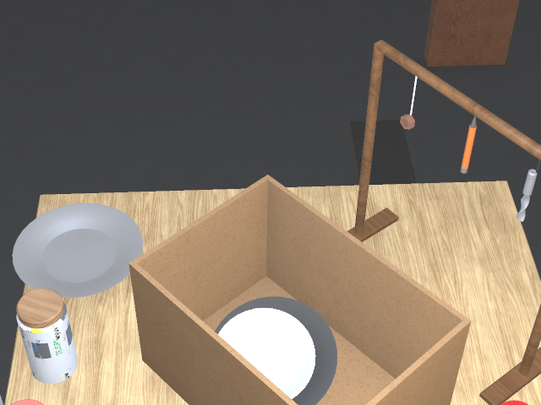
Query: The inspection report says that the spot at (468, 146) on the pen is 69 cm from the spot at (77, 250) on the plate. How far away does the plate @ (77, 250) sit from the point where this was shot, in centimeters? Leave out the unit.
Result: 161
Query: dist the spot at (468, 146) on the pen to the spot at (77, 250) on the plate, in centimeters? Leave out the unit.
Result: 69
